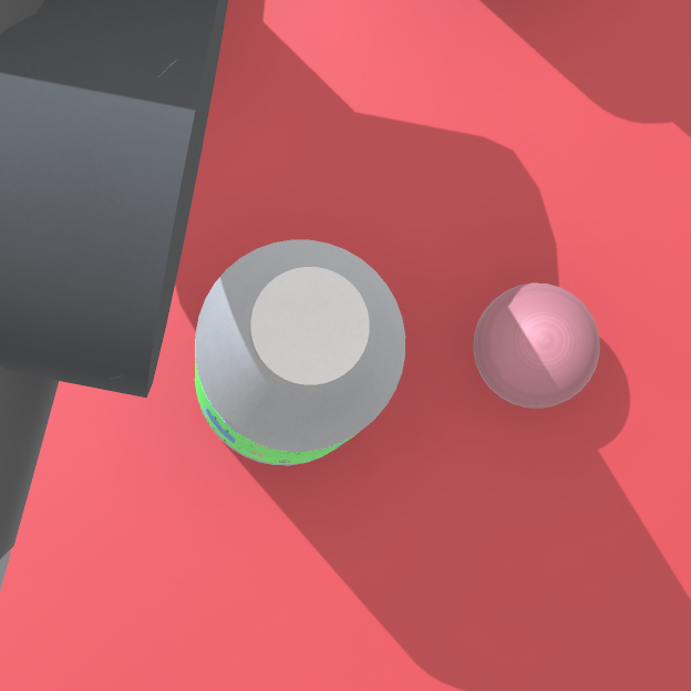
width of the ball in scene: 39 millimeters
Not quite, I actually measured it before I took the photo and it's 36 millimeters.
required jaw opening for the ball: 36 millimeters
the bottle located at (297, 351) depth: 575 millimeters
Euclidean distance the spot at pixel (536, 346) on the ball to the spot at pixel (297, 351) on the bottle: 152 millimeters
